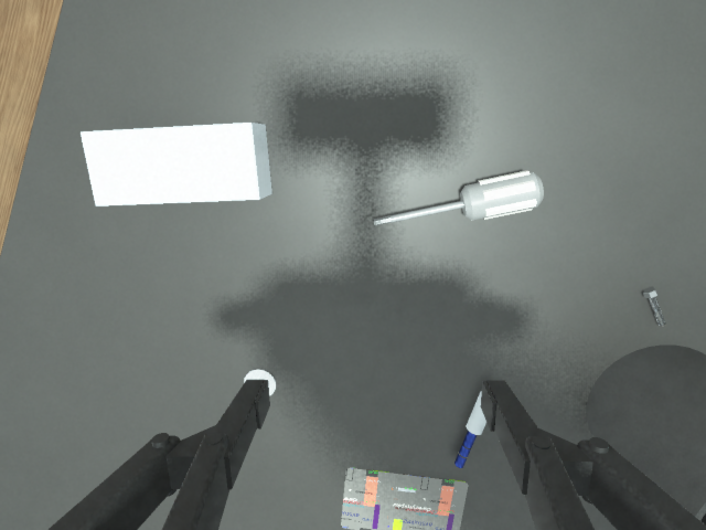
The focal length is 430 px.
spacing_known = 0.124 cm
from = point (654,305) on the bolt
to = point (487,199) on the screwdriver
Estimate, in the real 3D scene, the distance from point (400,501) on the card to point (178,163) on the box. Roughly 0.269 m.
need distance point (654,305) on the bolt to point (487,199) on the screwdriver That 0.124 cm doesn't fit this picture. I'd estimate 0.124 m.
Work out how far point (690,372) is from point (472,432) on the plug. Roughly 0.125 m.
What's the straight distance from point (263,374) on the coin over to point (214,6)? Roughly 0.22 m.
